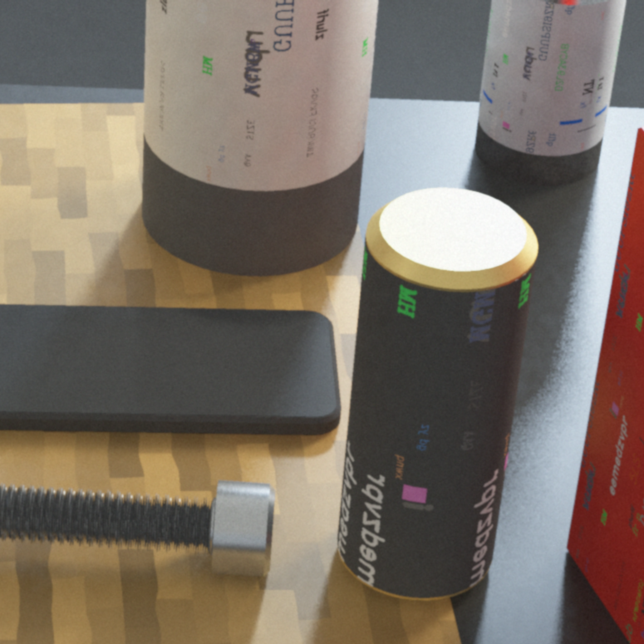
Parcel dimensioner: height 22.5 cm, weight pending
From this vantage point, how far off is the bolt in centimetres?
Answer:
78.9 centimeters
